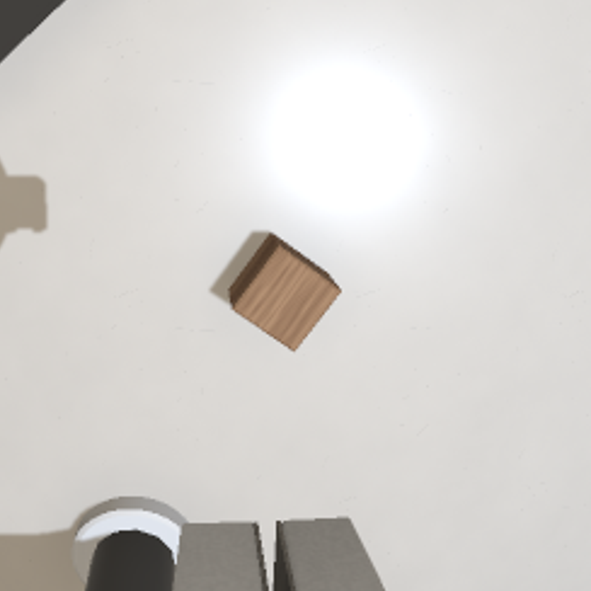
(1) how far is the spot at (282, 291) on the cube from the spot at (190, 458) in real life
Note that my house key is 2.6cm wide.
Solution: 14.7cm
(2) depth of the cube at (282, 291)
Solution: 37.4cm
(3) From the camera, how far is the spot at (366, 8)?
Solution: 38.1cm
